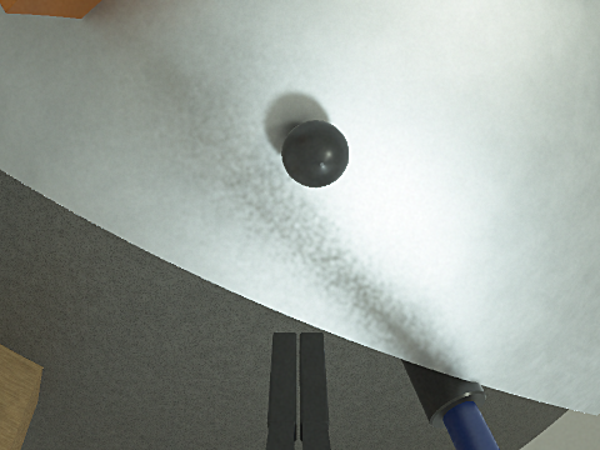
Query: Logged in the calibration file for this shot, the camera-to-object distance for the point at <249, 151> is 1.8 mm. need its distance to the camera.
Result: I think there's been a mix-up: it looks like 237 mm, not 1.8 mm.
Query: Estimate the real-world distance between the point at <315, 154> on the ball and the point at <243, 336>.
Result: 1463 mm
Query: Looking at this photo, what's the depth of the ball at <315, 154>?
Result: 201 mm
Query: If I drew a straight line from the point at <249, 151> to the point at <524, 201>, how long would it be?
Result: 252 mm
